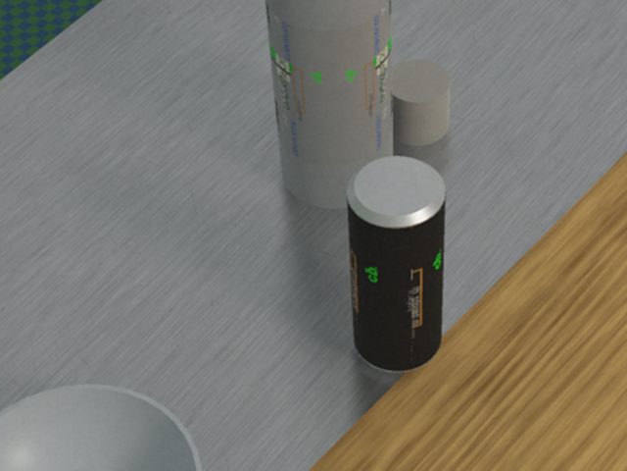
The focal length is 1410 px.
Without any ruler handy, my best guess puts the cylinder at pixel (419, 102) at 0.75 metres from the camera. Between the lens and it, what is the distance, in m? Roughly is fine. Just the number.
0.94
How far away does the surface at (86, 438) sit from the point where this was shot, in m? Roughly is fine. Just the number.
0.8
